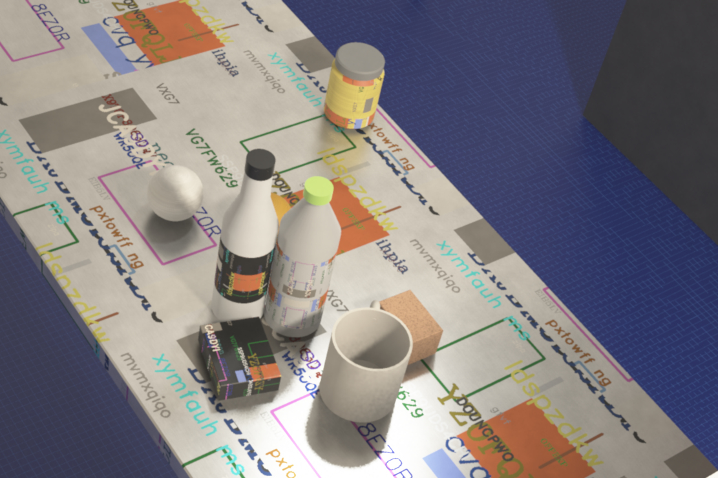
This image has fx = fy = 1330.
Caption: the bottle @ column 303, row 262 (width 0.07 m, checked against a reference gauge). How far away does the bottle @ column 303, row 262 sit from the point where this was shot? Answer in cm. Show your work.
Actual span ≈ 7.0 cm (as stated)
Endpoints: (274, 251), (334, 262)
Span in pixels = √((334 - 274)² + (262 - 251)²) = 61 px
Distance = focal length × actual span / span in pixels = 1330 × 7.0 / 61 = 152.6 cm
